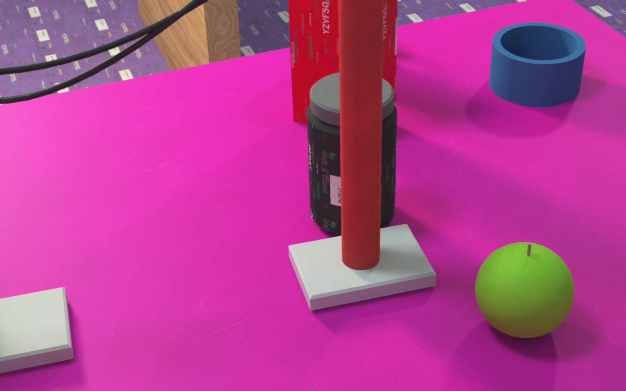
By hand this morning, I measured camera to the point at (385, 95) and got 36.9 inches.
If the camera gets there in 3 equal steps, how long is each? That comes to 12.3 inches.
